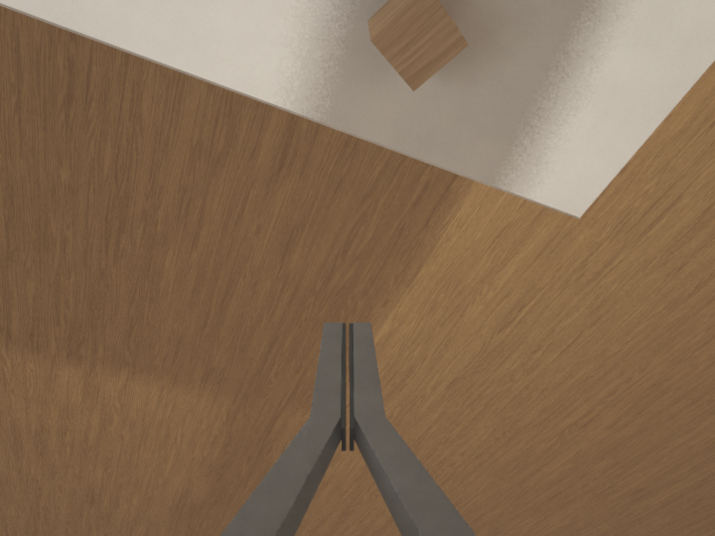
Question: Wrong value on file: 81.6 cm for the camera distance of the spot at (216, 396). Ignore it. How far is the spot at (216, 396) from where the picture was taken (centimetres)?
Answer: 156.1

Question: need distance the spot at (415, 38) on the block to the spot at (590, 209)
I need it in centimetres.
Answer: 106.6

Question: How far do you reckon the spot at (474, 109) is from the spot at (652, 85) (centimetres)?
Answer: 7.9

